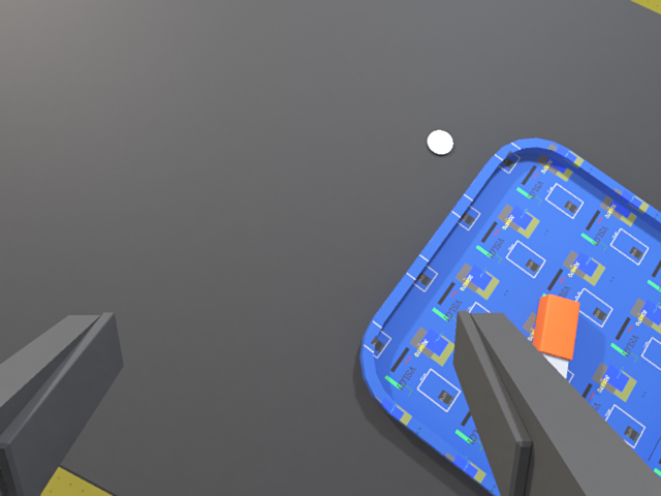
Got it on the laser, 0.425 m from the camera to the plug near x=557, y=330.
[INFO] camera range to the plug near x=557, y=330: 0.425 m.
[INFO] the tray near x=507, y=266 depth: 0.455 m.
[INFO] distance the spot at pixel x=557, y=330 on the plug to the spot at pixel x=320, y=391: 0.192 m.
